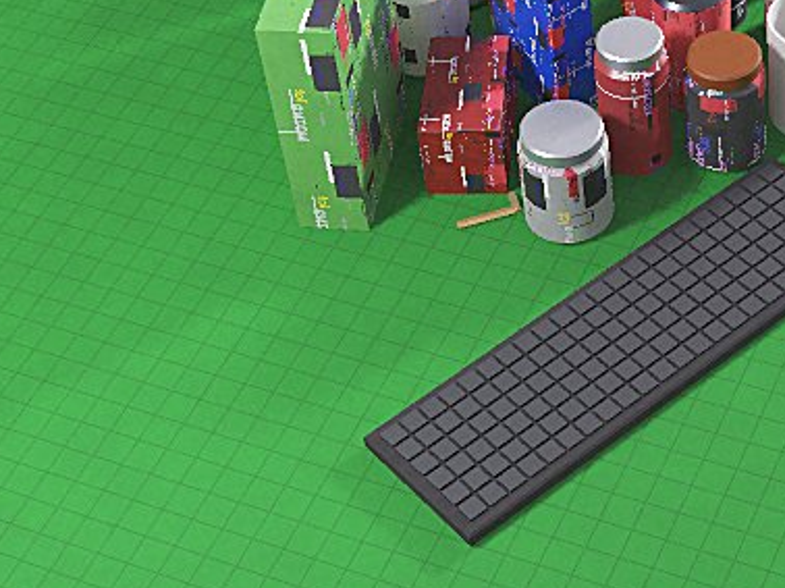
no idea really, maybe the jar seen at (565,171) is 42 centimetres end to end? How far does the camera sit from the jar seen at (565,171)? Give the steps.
Real size ≈ 11.8 cm
Endpoints: (558, 100), (572, 242)
Size in the image = sqrt((572 - 558)^2 + (242 - 100)^2) = 143 px
Focal length ≈ 2230 px
Depth = focal length * real size / size in the image = 2230 * 11.8 / 143 = 184.0 cm
